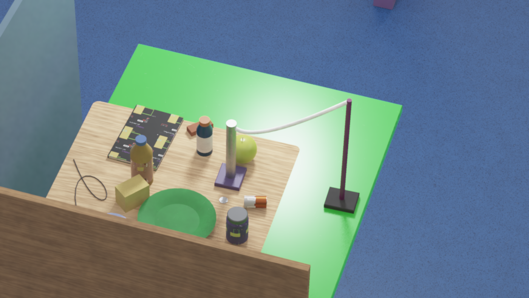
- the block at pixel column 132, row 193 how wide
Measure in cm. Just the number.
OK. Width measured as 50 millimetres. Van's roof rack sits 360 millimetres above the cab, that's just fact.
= 5
